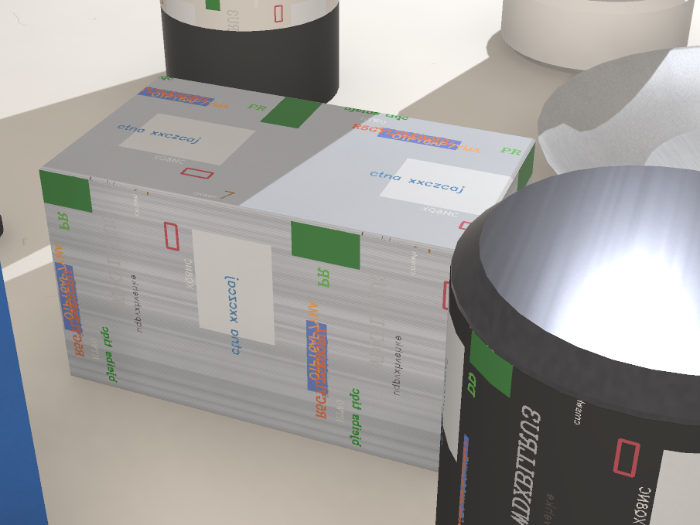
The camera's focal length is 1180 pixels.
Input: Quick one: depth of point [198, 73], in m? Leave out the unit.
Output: 0.488
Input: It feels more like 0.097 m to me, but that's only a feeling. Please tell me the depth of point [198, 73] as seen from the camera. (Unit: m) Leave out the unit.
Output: 0.488
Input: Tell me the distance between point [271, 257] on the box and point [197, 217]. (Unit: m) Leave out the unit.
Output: 0.022
